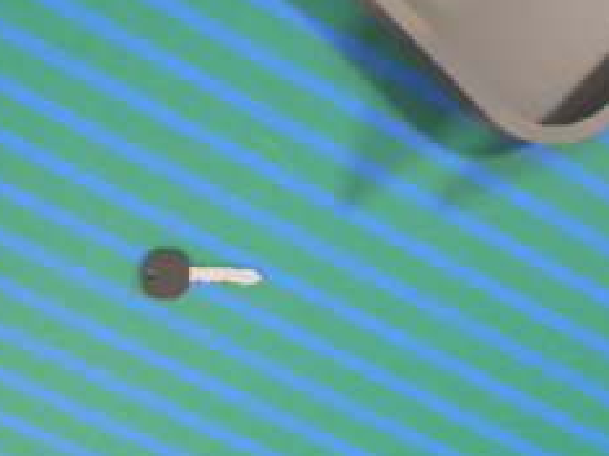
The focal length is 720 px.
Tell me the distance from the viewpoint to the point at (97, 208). Somewhere near 24.8 cm.
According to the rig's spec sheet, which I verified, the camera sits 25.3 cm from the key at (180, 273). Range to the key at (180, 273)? It's 25.3 cm away.
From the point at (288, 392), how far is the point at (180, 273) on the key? Straight line: 6.2 cm.
